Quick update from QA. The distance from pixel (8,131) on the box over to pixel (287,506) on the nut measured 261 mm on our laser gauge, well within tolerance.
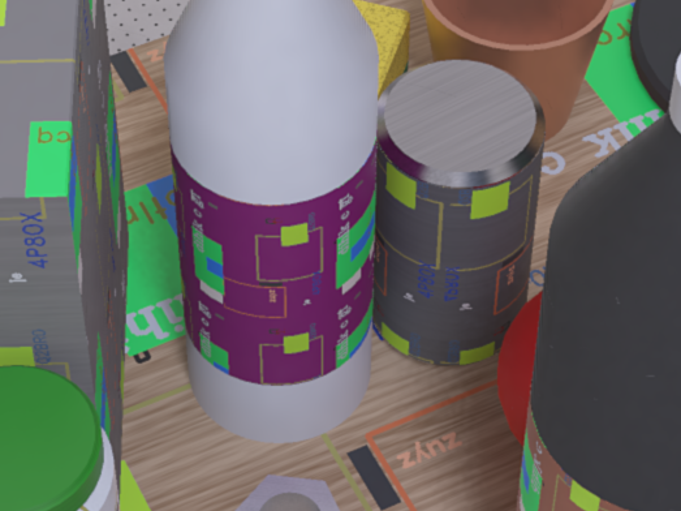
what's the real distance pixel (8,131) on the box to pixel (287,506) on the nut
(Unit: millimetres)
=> 261 mm
